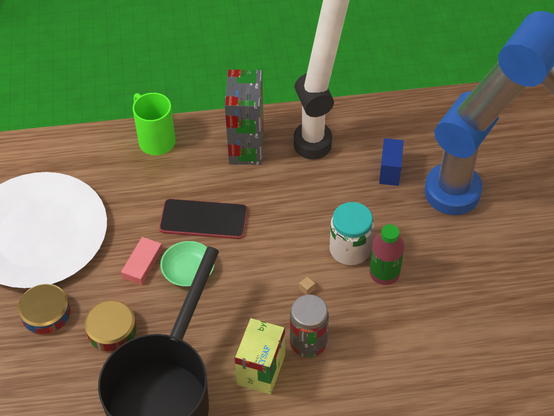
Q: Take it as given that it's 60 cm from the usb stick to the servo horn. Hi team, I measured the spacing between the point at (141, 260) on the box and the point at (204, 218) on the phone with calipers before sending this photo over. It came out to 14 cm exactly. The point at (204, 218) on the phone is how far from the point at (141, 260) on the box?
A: 14 cm.
